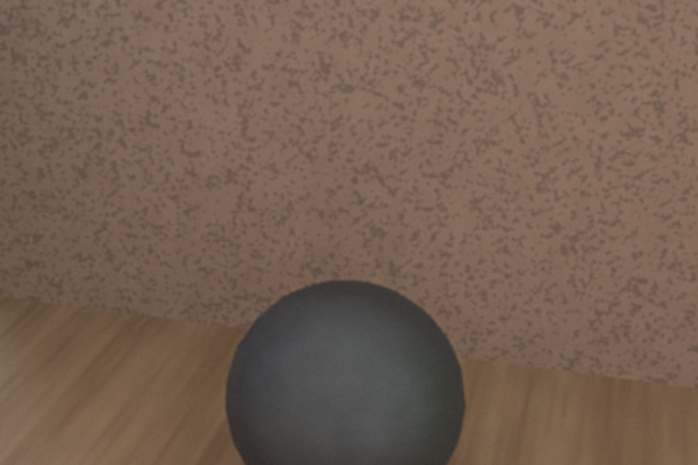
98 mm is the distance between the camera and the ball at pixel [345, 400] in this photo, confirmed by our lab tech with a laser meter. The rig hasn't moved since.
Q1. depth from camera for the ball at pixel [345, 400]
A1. 98 mm

